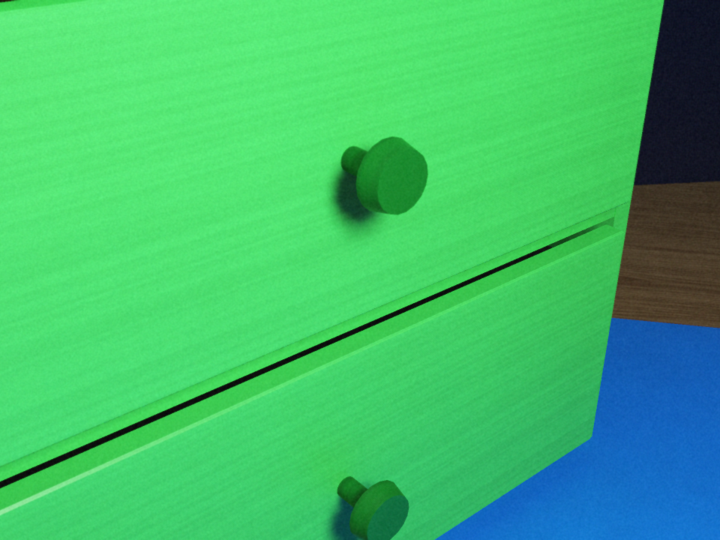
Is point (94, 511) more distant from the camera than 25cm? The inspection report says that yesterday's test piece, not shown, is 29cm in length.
yes
